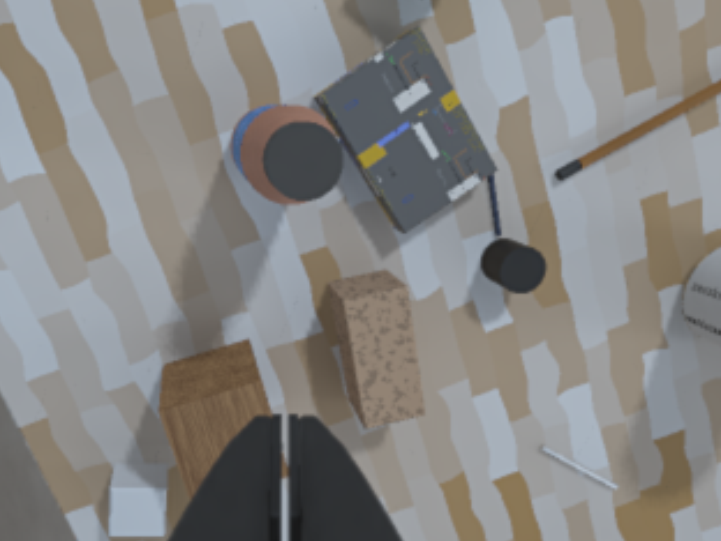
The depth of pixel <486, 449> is 46.4 cm.
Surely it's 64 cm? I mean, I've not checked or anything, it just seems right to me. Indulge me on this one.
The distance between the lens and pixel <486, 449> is 46.4 cm.
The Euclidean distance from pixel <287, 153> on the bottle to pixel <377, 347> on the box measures 14.7 cm.
